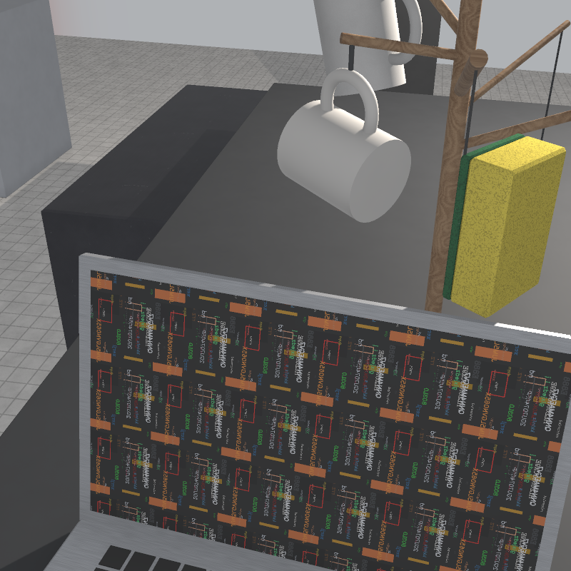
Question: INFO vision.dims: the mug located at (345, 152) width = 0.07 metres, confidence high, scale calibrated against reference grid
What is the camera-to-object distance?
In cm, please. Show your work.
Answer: Physical size = 7.0 cm (your figure)
Edges: (299, 109), (406, 180)
Apparent size = √((406 - 299)² + (180 - 109)²) = 128 px
Focal length ≈ 710 px
Distance from the camera = focal length · physical size / apparent size = 710 · 7.0 / 128 = 38.8 cm
